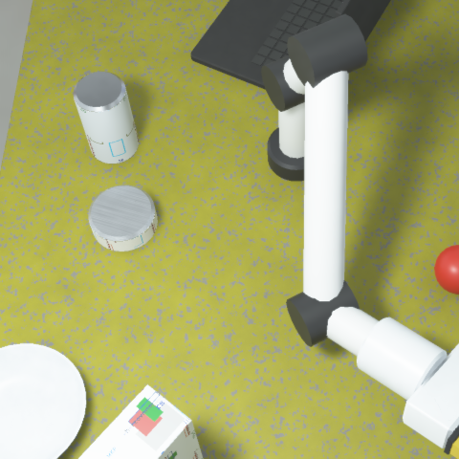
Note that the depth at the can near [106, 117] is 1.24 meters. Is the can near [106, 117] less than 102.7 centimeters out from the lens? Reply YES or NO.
NO
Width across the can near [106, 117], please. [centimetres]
The span of the can near [106, 117] from edge to edge is 6.7 centimeters.
